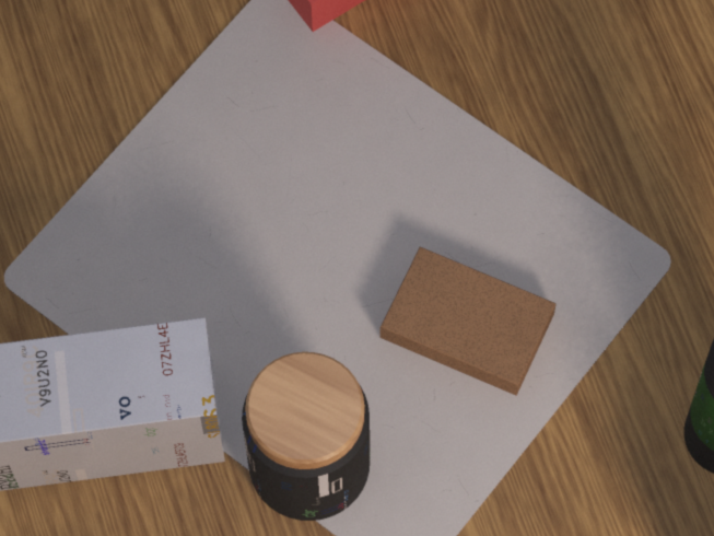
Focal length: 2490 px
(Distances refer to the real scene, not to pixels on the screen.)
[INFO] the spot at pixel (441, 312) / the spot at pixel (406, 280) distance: 0.03m.
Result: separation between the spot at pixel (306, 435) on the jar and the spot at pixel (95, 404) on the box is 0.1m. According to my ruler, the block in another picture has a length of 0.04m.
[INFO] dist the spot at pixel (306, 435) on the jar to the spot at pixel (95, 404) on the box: 0.1m.
